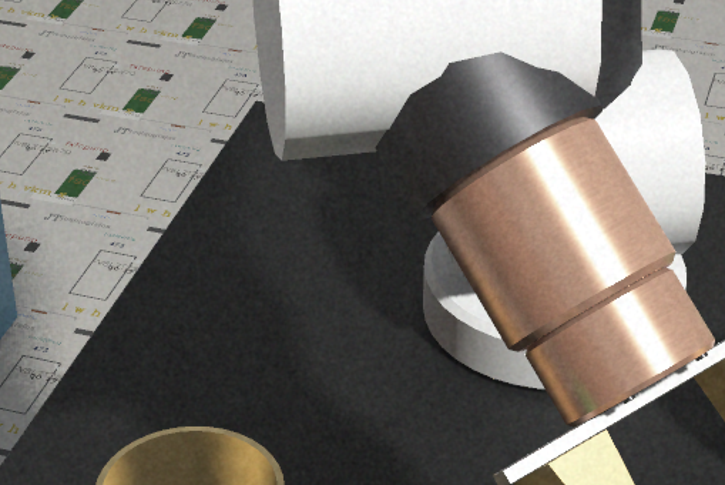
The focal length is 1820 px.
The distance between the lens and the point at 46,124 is 269.7 centimetres.
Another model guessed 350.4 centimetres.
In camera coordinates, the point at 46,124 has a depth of 269.7 centimetres.
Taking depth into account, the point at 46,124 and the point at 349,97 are 209.8 centimetres apart.
